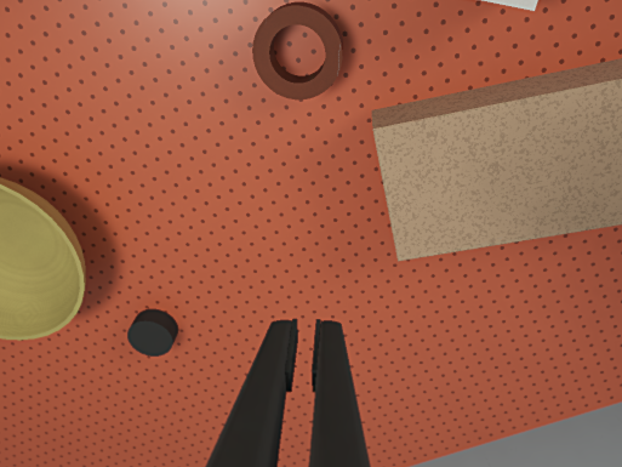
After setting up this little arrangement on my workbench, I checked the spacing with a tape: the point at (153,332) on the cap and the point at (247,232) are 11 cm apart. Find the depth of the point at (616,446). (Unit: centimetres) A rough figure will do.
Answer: ~52 cm.
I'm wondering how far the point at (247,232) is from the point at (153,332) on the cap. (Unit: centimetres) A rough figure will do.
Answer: 11 cm.
